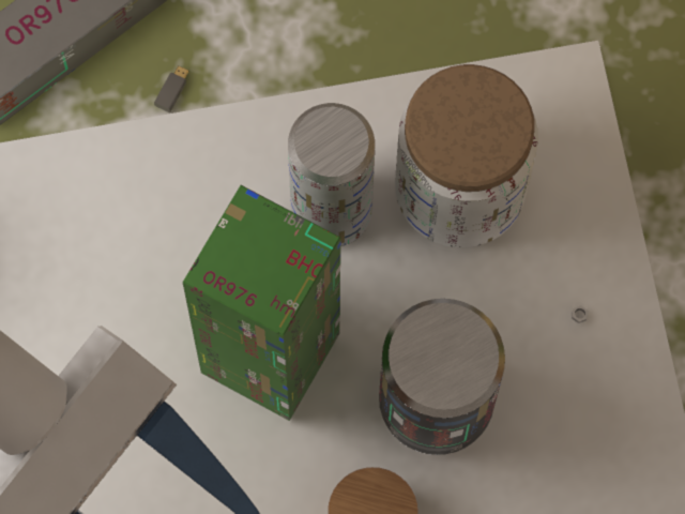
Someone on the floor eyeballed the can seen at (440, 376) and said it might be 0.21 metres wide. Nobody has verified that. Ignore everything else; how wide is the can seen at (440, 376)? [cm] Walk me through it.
Distance from the camera ≈ 147.0 cm
Endpoints: (381, 361), (497, 391)
Apparent size = √((497 − 381)² + (391 − 361)²) = 120 px
Focal length ≈ 2460 px
True size = distance from the camera × apparent size / focal length = 147.0 × 120 / 2460 = 7.2 cm
